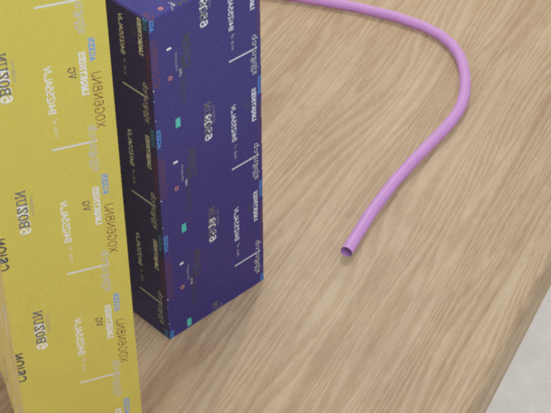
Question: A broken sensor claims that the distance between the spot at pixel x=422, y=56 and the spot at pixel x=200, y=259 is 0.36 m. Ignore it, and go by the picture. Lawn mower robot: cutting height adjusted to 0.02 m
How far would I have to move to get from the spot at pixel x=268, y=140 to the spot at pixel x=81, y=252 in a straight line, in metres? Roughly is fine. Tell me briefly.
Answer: Close to 0.29 m.

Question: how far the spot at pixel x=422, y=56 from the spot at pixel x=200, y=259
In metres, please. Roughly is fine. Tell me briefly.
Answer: Around 0.29 m.

